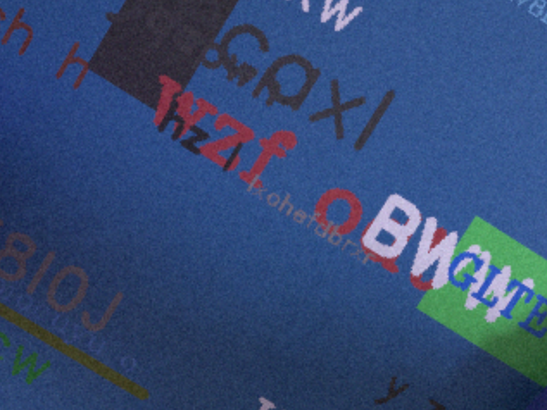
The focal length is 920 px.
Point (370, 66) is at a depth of 17.4 cm.
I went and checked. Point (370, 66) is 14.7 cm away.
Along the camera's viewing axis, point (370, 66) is 14.7 cm out.
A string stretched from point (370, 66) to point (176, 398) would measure 6.4 cm.
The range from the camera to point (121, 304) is 15.4 cm.
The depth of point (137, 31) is 15 cm.
